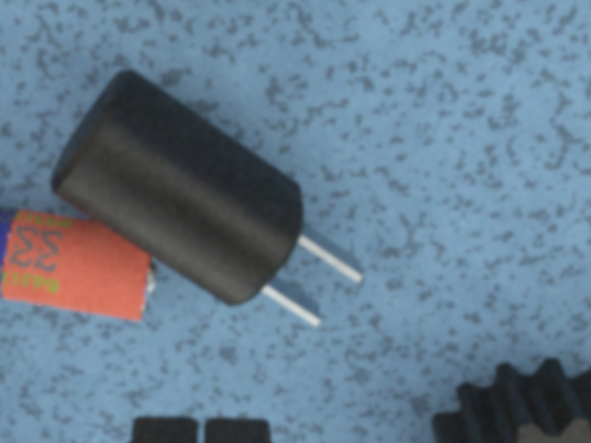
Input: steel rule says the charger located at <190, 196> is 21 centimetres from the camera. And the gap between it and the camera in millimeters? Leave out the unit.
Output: 210
